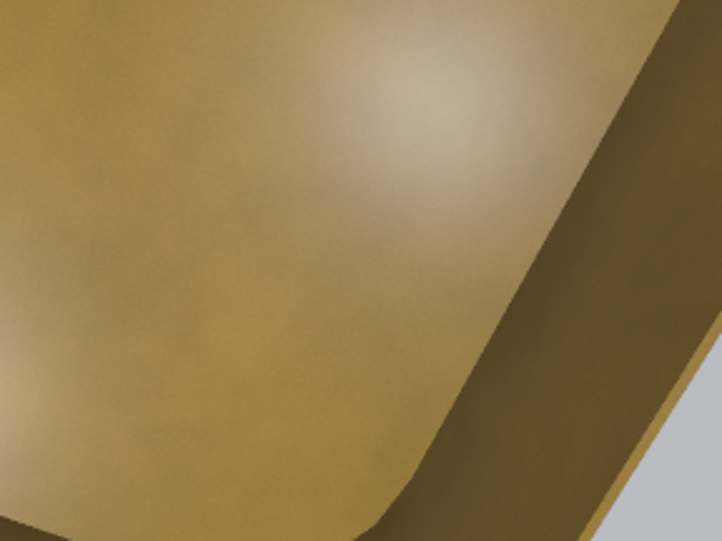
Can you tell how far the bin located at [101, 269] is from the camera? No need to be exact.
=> roughly 0.3 m
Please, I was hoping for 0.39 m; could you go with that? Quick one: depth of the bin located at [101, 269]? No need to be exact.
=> roughly 0.3 m
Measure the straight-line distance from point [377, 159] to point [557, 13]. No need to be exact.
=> roughly 0.05 m
